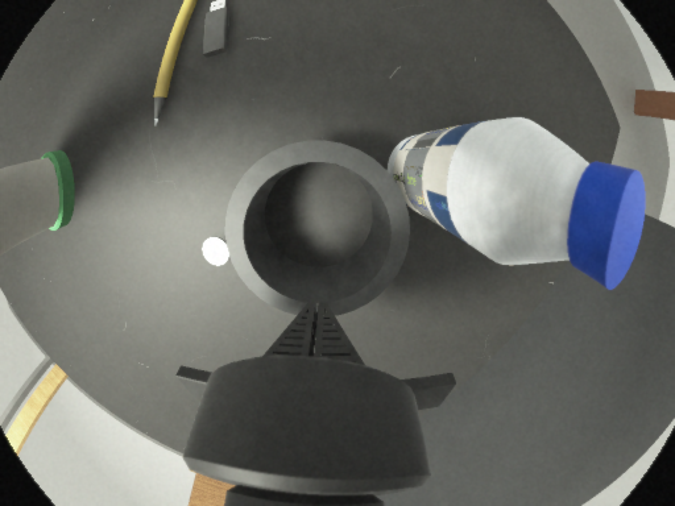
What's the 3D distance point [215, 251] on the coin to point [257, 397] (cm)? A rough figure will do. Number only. 15
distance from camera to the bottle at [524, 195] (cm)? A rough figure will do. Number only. 5
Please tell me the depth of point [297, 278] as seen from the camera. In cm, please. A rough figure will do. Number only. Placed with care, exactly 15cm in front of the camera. 15
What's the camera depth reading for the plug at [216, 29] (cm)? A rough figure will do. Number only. 9
